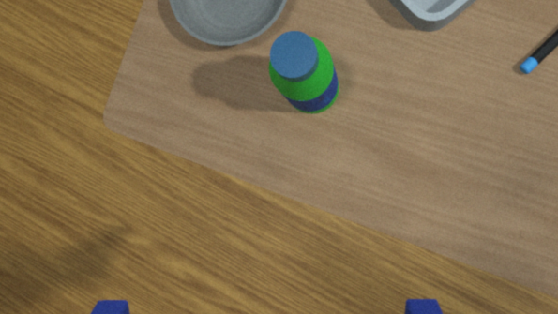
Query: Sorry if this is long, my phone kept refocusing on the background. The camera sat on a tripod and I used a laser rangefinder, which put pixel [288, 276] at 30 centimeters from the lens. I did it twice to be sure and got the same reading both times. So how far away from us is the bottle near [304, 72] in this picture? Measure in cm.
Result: About 22.8 centimeters
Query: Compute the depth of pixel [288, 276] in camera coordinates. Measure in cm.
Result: 30 centimeters
